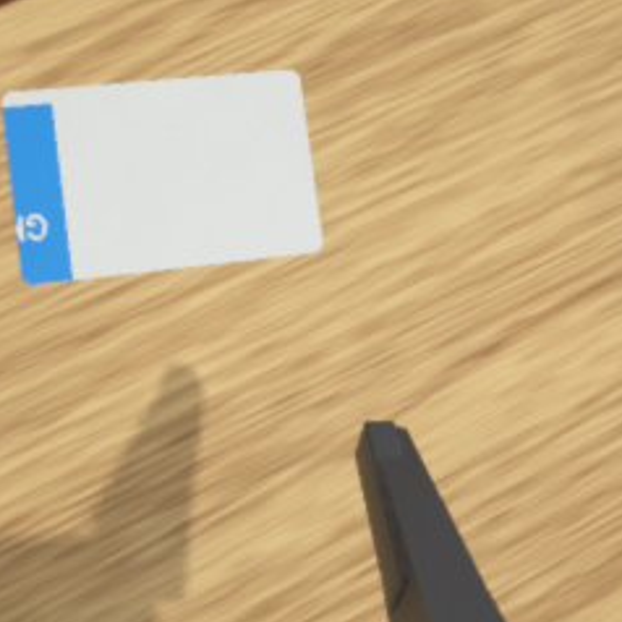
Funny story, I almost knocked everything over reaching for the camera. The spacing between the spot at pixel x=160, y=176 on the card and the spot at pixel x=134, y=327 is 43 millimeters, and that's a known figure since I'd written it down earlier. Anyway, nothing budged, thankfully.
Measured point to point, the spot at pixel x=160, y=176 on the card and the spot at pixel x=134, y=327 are 43 millimeters apart.
